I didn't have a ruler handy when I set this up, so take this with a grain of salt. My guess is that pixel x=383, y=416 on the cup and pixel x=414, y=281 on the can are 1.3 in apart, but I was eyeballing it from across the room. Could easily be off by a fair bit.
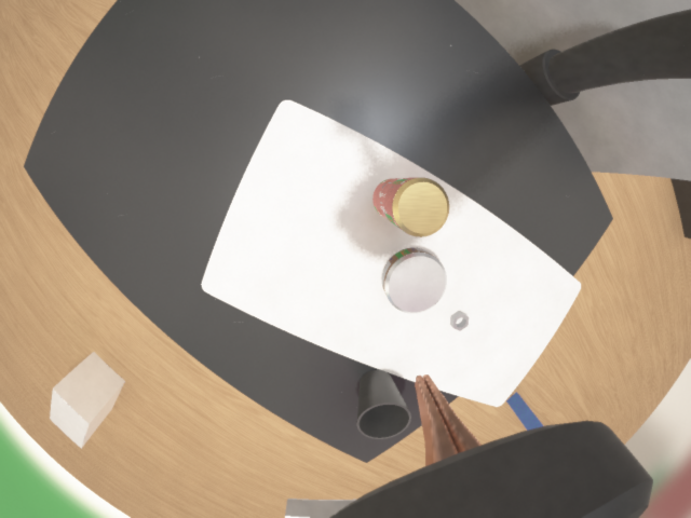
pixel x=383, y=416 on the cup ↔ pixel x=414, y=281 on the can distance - 8.6 in
